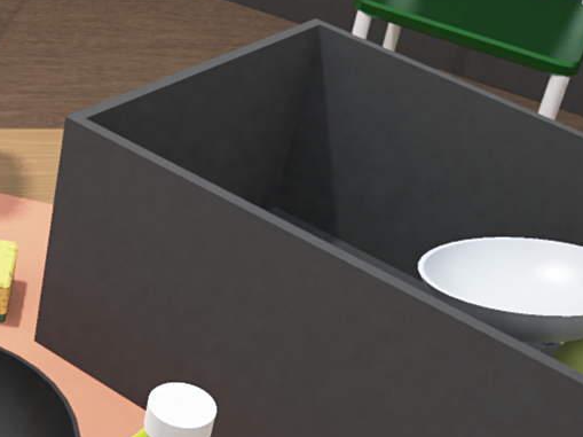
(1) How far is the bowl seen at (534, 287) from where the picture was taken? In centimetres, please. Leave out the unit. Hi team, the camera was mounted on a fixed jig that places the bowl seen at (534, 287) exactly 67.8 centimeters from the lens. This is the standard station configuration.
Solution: 67.8
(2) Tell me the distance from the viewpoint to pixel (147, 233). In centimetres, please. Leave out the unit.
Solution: 63.9
